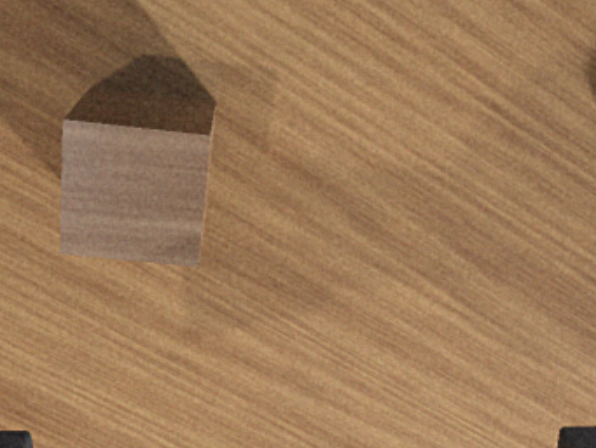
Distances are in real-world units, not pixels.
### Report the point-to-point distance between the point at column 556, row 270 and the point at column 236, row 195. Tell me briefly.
~8 cm

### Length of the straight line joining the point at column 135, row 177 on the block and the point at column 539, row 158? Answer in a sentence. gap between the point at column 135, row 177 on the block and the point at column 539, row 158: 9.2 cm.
It comes to 9.2 cm.

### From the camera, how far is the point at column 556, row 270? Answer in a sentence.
The depth is 20.1 cm.

